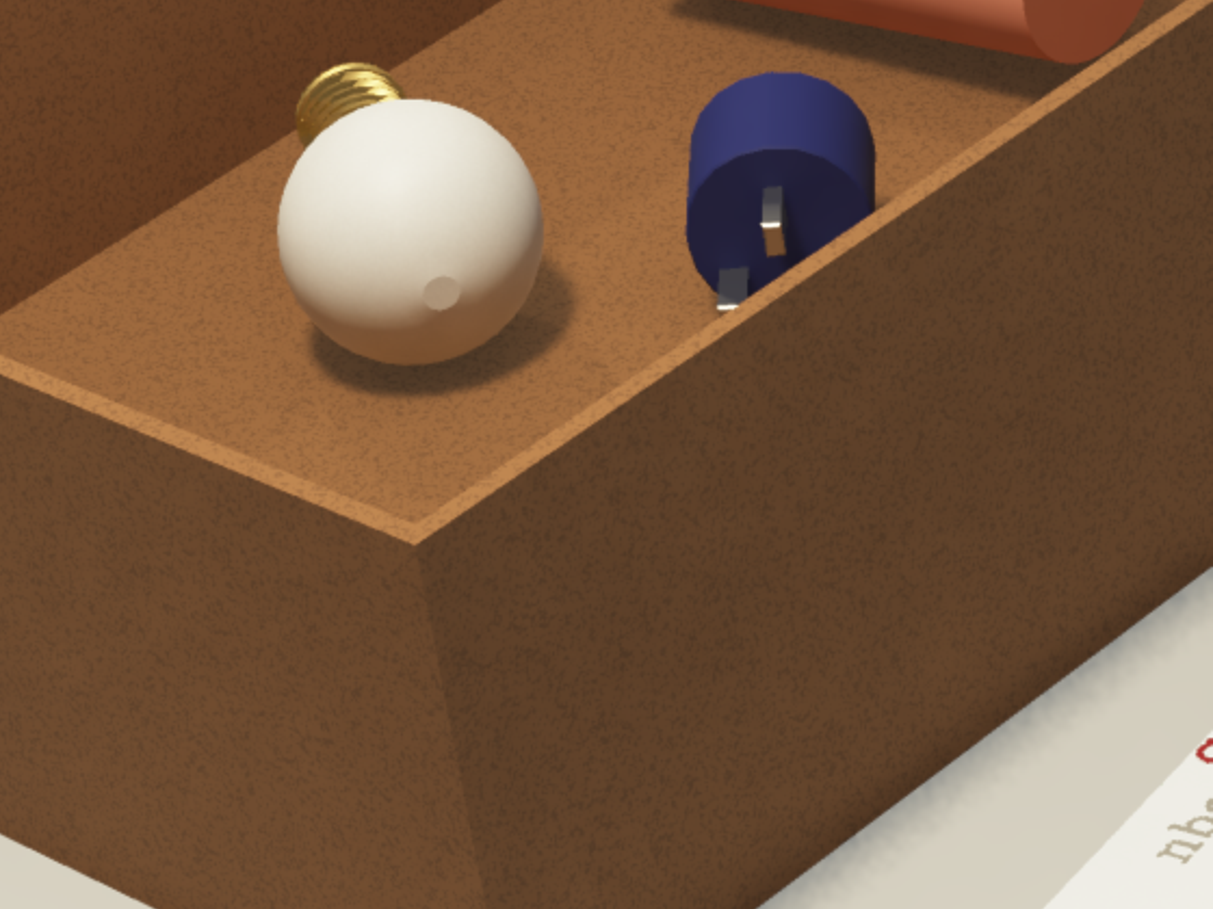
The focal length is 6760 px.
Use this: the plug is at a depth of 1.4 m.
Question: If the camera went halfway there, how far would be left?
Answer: 0.7 m

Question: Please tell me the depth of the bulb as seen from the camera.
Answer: 1.39 m

